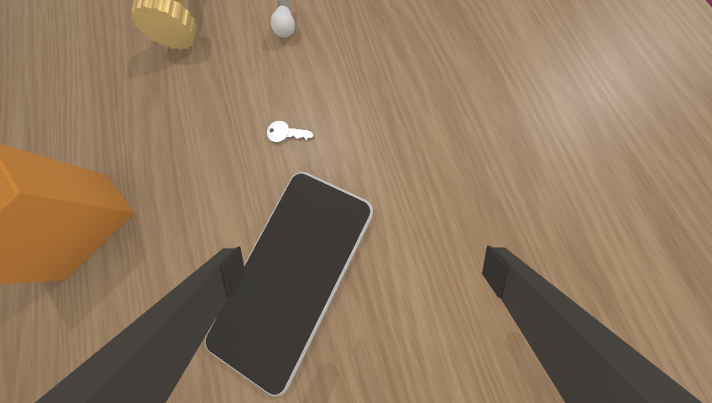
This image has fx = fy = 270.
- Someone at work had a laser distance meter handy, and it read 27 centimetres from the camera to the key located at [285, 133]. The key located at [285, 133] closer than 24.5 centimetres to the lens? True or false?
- False
